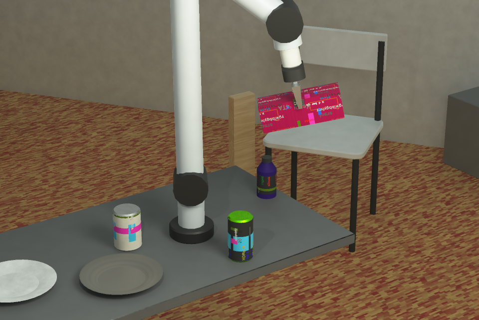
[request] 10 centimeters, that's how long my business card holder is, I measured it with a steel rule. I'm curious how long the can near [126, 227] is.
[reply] It's about 13 centimeters long.
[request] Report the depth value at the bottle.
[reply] 311 centimeters or so.
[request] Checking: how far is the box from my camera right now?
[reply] Approximately 277 centimeters.
